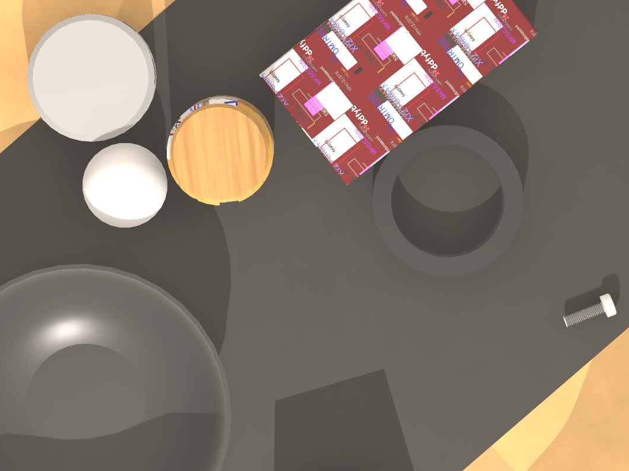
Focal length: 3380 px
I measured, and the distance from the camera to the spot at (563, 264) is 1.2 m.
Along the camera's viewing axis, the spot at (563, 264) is 1.2 m out.
